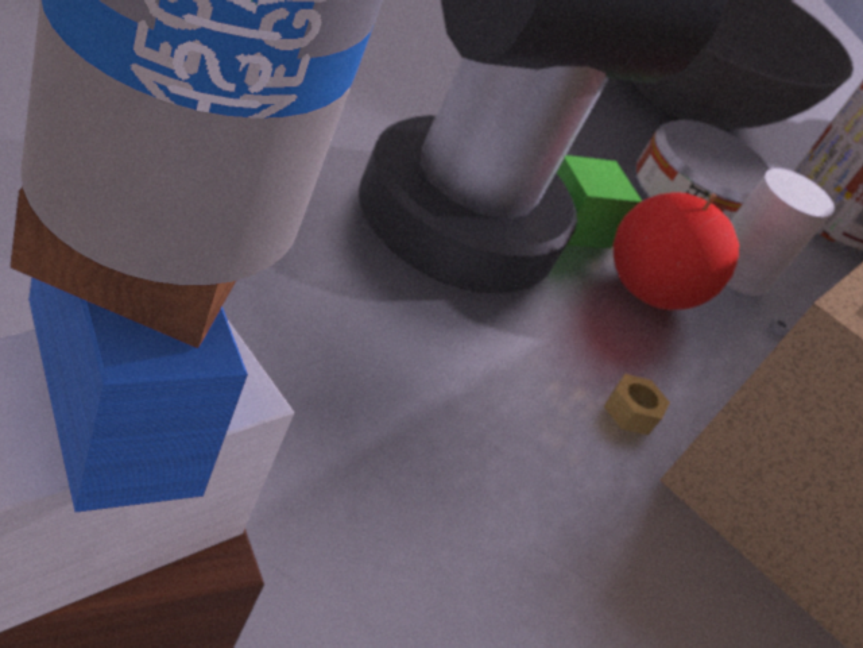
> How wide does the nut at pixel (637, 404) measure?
2.5 cm.
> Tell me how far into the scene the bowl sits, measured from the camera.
81.3 cm.
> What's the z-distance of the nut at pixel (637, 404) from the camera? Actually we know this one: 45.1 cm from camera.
45.1 cm.
